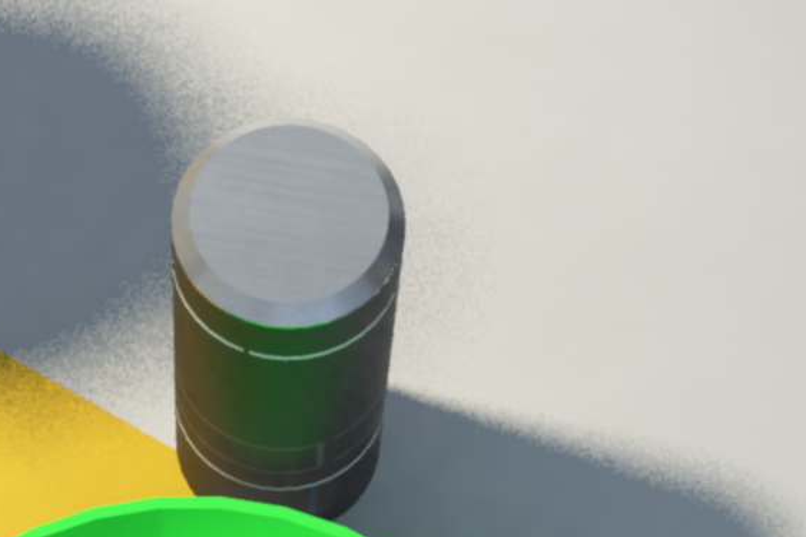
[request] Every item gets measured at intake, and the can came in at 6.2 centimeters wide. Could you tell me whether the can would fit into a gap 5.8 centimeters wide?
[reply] No
